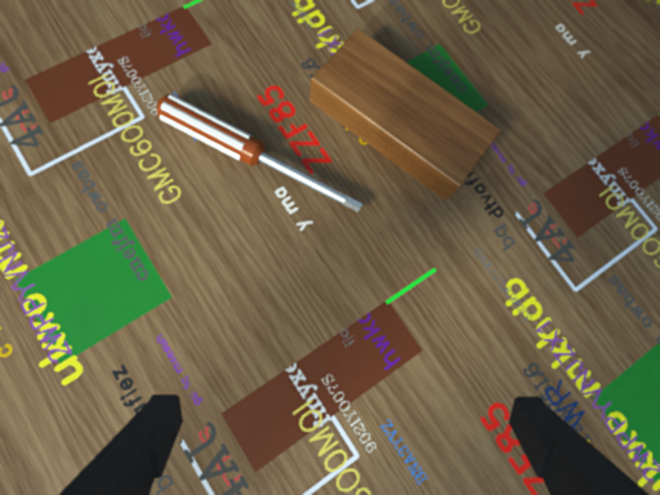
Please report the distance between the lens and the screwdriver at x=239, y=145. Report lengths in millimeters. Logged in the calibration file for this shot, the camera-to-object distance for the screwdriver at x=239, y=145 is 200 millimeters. 200
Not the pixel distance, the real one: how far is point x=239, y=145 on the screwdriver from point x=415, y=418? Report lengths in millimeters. 147
